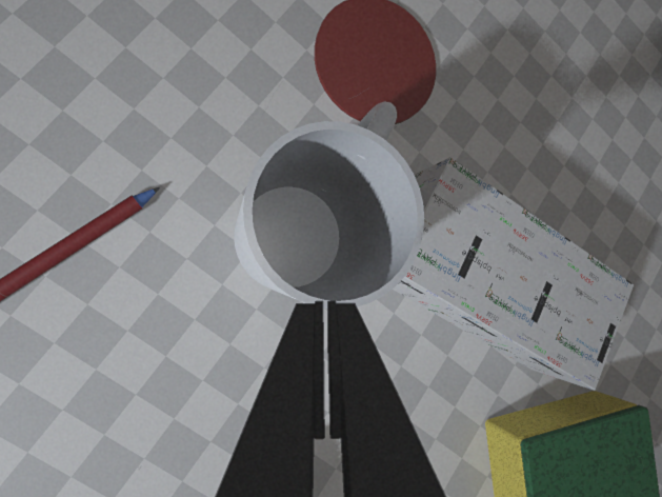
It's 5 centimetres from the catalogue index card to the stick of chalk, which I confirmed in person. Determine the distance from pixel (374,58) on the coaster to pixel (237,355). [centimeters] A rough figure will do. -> Approximately 22 centimetres
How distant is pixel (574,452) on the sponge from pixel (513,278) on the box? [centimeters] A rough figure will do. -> Approximately 12 centimetres
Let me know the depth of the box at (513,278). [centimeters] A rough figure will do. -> Approximately 23 centimetres
